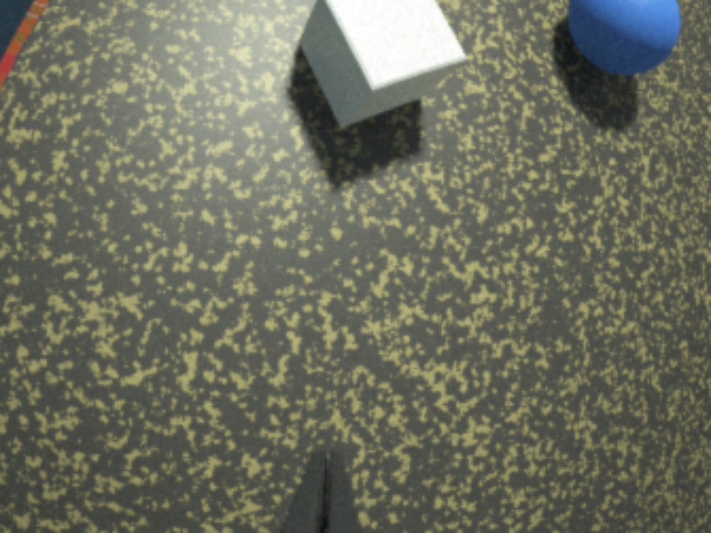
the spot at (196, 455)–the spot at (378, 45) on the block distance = 177 millimeters
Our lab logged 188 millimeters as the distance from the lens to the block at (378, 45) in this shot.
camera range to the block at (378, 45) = 188 millimeters
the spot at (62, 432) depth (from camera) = 184 millimeters
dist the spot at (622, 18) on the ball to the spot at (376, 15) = 136 millimeters
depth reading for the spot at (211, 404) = 204 millimeters
